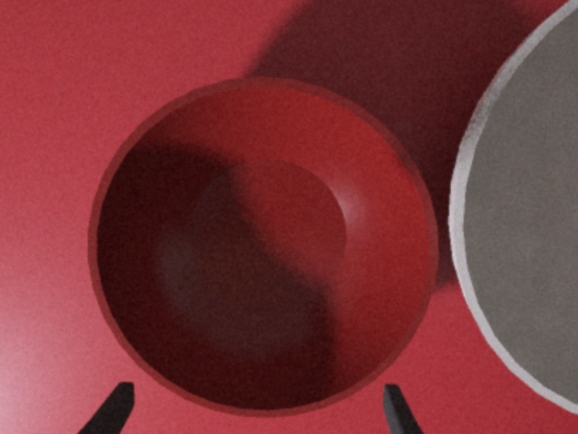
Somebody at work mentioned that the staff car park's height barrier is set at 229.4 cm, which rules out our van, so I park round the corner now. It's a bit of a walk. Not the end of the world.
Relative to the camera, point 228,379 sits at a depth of 20.3 cm.
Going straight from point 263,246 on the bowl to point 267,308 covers 2.6 cm.
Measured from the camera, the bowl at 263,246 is 21.8 cm away.
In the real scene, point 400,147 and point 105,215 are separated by 9.9 cm, point to point.
